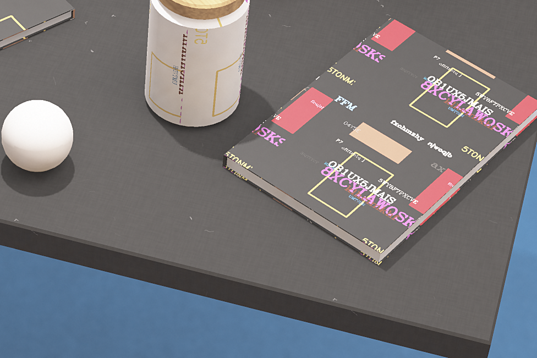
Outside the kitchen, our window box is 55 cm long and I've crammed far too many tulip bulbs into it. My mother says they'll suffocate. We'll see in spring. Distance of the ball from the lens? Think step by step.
Physical size ≈ 5.5 cm
Edges: (1, 136), (72, 136)
Size in the image = 72 - 1 = 71 px
Focal length ≈ 2000 px
Distance = focal length · physical size / size in the image = 2000 · 5.5 / 71 = 154.9 cm
